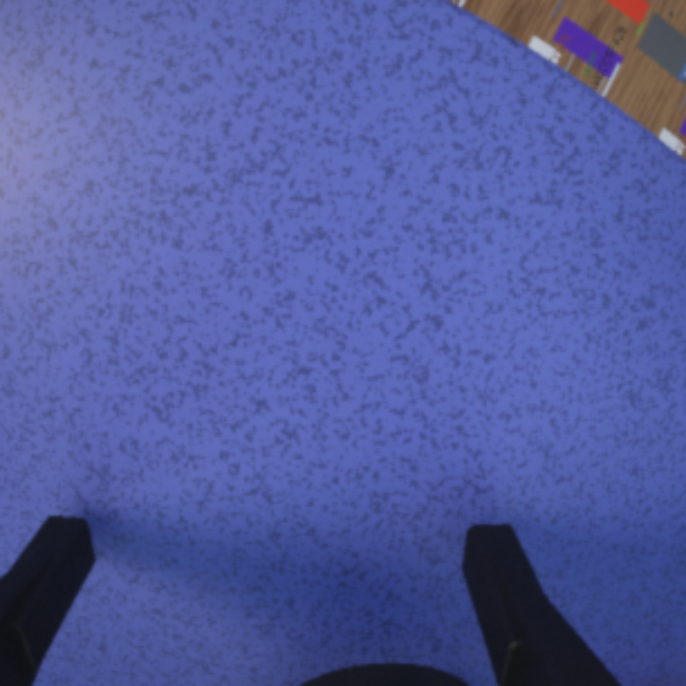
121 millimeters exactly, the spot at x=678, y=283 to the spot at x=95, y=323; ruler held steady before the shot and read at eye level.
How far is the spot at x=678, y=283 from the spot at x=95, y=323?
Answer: 121 millimeters.
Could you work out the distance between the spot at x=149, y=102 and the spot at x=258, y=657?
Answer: Approximately 133 millimeters.
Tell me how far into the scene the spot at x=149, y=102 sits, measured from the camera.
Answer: Approximately 100 millimeters.
